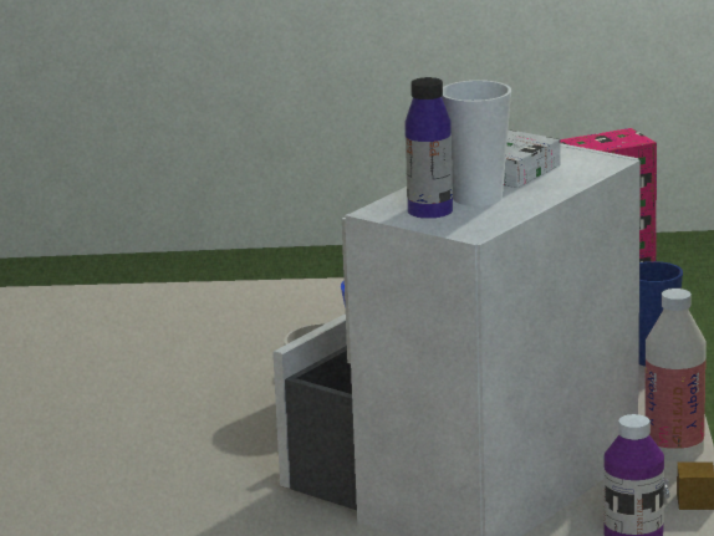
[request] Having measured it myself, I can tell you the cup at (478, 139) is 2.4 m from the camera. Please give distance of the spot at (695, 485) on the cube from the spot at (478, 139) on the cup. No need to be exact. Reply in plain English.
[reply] Taking depth into account, the spot at (695, 485) on the cube and the spot at (478, 139) on the cup are 0.5 m apart.
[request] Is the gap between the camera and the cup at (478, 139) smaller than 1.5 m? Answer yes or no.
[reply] no
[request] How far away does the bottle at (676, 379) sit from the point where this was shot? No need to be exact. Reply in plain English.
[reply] The distance between the lens and the bottle at (676, 379) is 2.6 m.
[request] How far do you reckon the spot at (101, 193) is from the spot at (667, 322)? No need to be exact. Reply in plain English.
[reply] In the real scene, the spot at (101, 193) and the spot at (667, 322) are separated by 3.2 m, point to point.
